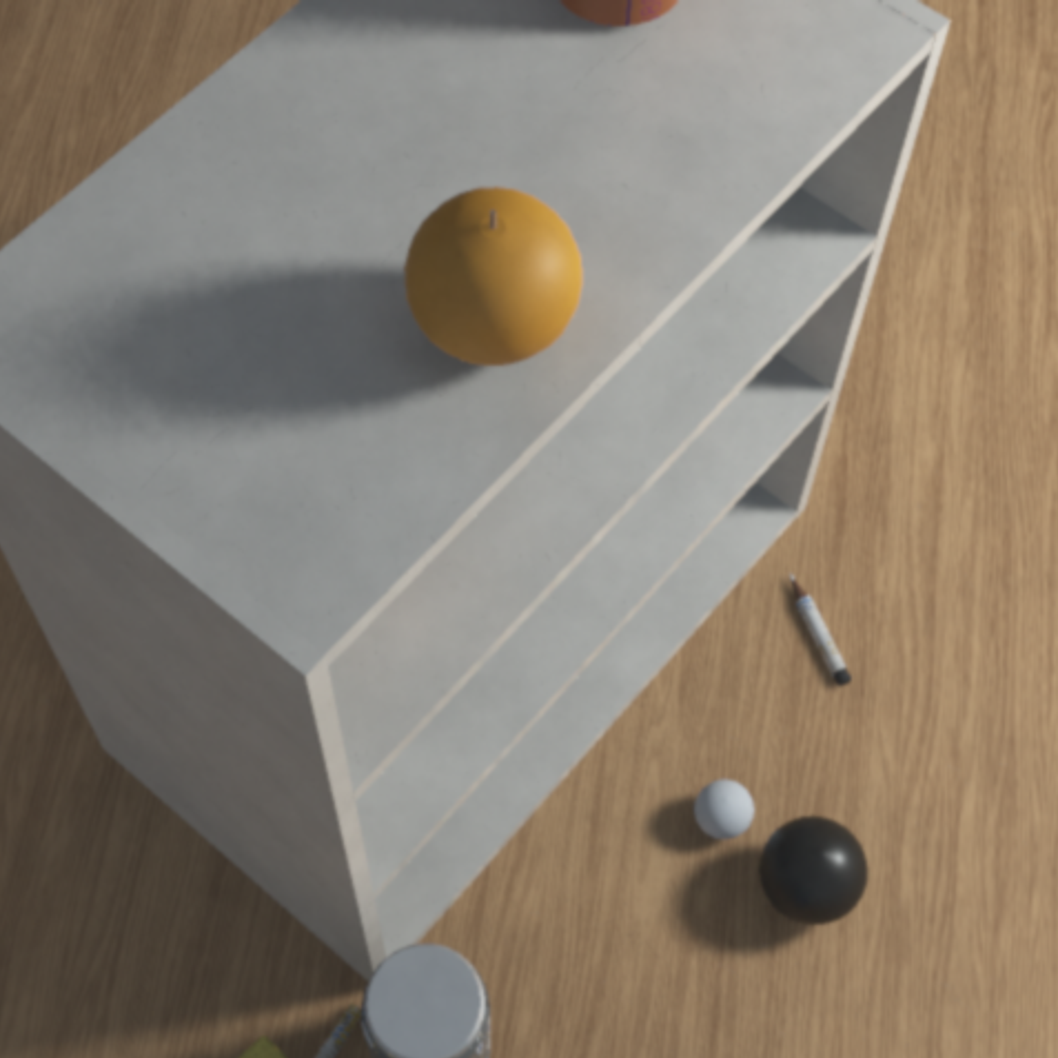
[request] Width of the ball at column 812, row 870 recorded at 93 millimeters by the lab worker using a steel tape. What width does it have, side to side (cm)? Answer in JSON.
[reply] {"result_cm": 9.3}
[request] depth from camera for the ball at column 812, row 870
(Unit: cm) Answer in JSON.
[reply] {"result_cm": 161}
